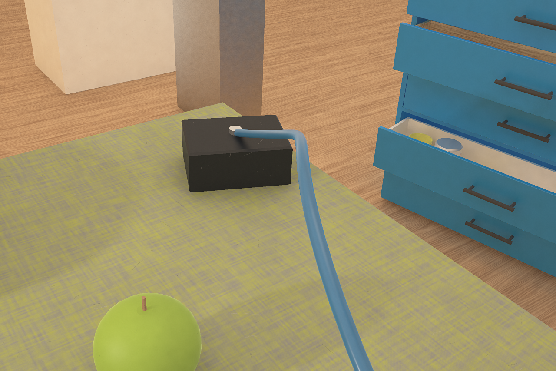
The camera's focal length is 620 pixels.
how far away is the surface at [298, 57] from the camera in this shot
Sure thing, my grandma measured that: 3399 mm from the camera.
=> 3399 mm
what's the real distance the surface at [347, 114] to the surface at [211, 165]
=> 2187 mm
